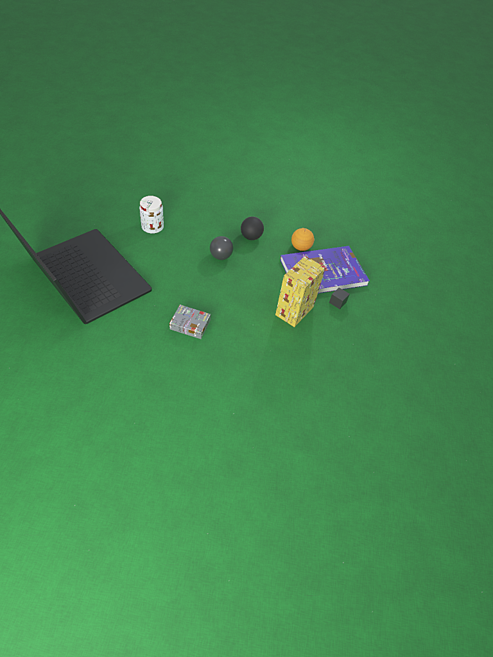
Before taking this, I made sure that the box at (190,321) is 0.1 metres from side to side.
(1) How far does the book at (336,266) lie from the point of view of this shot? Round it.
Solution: The camera is 1.6 metres from the book at (336,266).
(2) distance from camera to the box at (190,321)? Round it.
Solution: Depth: 1.4 metres.
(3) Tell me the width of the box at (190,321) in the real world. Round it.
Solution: 0.1 metres, as you mentioned.
